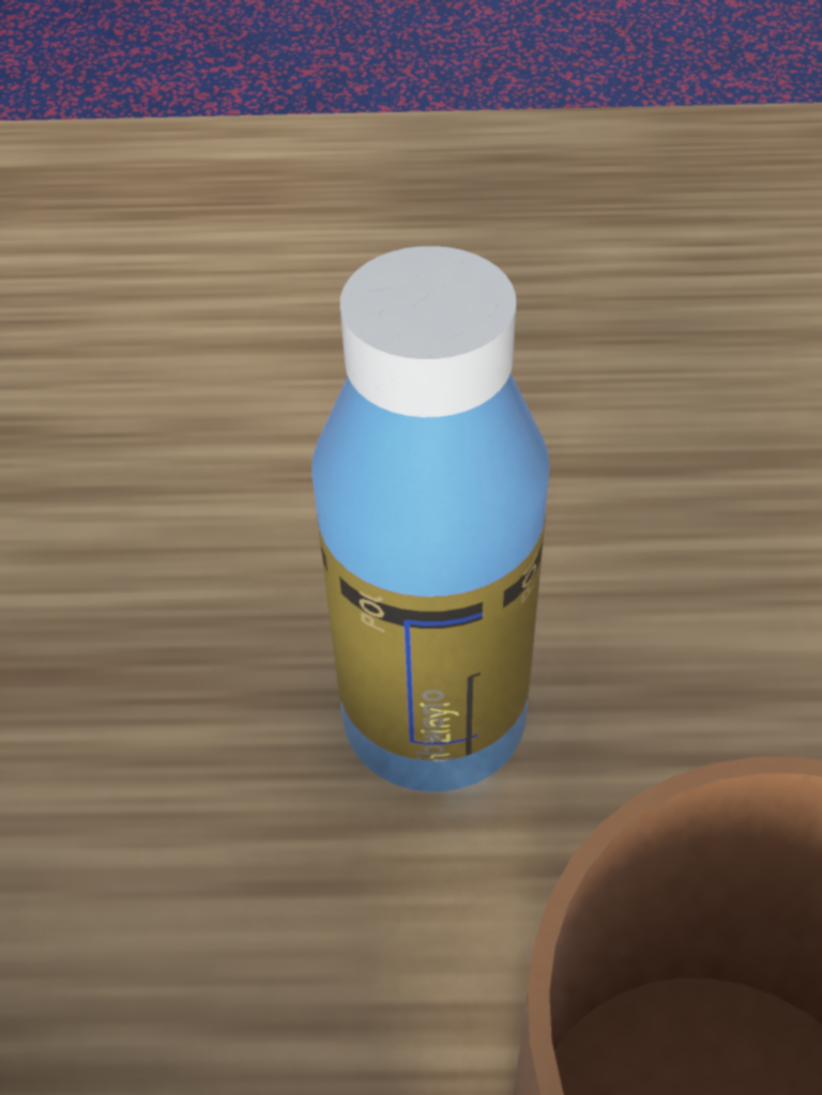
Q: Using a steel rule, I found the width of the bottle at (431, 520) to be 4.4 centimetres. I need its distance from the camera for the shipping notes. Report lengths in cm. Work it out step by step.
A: Actual size = 4.4 cm (as stated)
Endpoints: (319, 531), (545, 506)
Size in pixels = √((545 - 319)² + (531 - 506)²) = 227 px
Focal length ≈ 1230 px
Depth = focal length × actual size / size in pixels = 1230 × 4.4 / 227 = 23.8 cm
